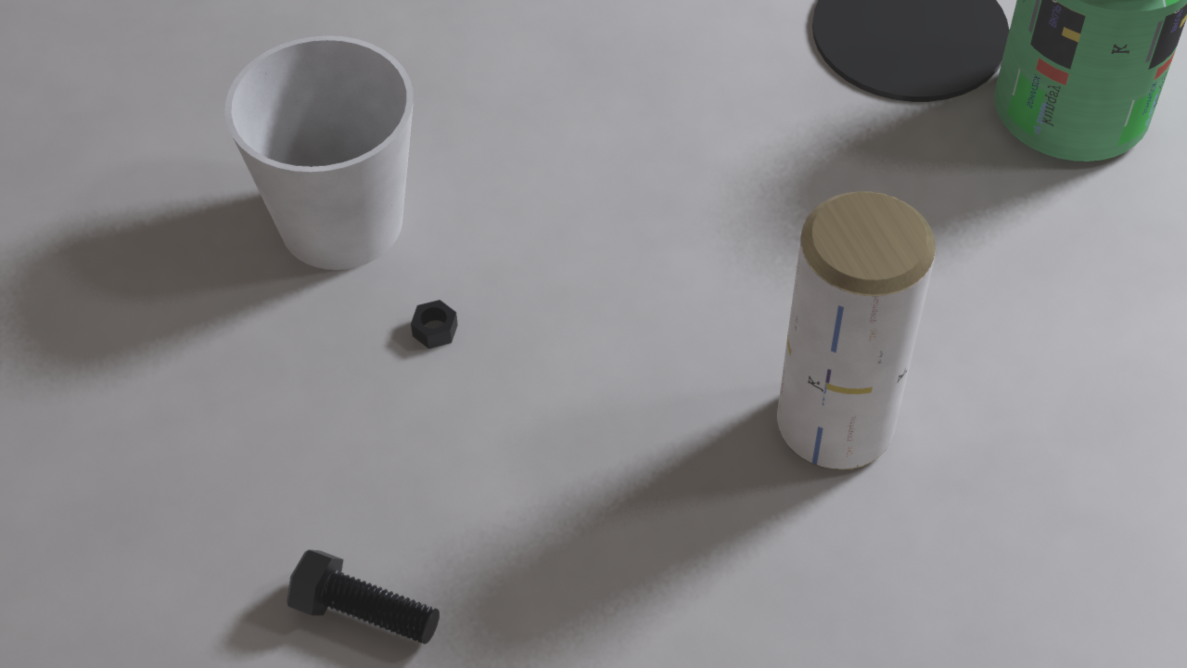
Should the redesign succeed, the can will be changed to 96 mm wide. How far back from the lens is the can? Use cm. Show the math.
Actual size: about 5.1 cm
Edges: (790, 316), (913, 344)
Size in pixels = sqrt((913 - 790)^2 + (344 - 316)^2) = 126 px
Focal length: about 1790 px
Depth = focal length * actual size / size in pixels = 1790 * 5.1 / 126 = 72.5 cm
